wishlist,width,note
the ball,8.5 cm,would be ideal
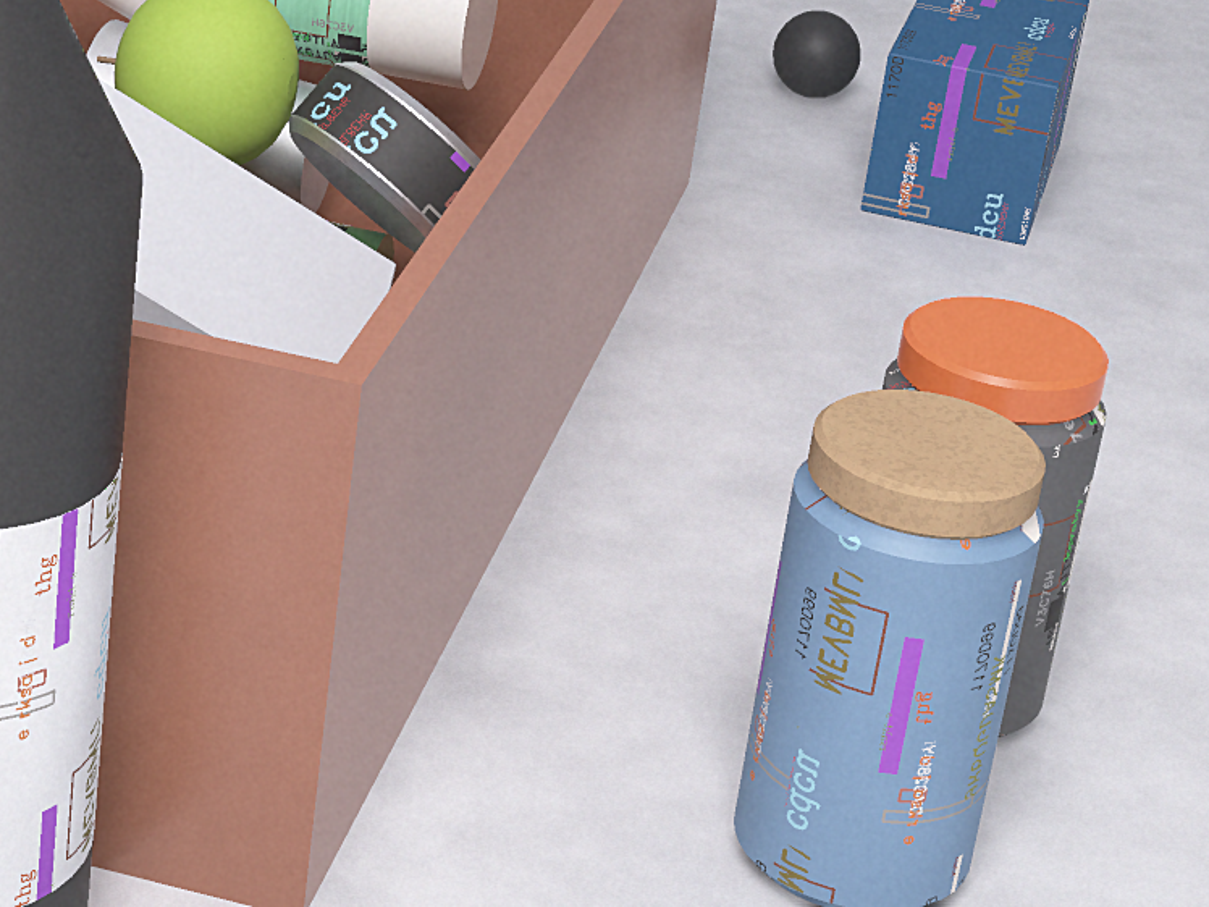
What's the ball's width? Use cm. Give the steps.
Distance ≈ 152.3 cm
Endpoints: (786, 84), (848, 23)
Size in pixels = sqrt((848 - 786)^2 + (84 - 23)^2) = 87 px
Focal length ≈ 3150 px
Actual size = distance * size in pixels / focal length = 152.3 * 87 / 3150 = 4.2 cm
